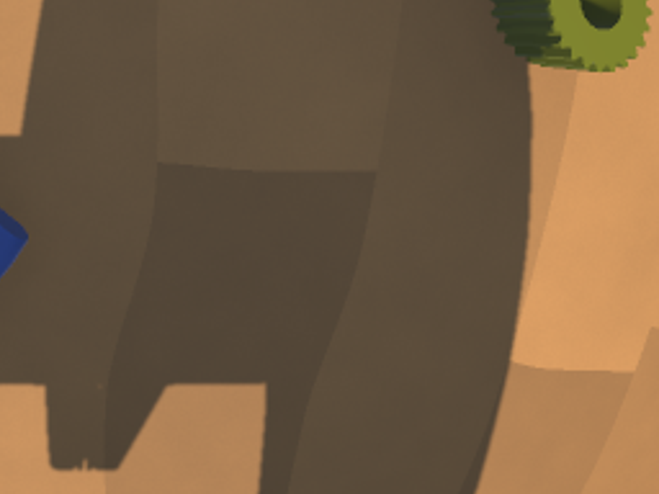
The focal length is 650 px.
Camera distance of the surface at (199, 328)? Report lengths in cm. 14.4
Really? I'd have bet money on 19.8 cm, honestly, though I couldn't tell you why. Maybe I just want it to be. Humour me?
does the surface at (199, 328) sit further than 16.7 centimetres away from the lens no
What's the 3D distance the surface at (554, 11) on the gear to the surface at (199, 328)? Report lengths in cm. 10.2
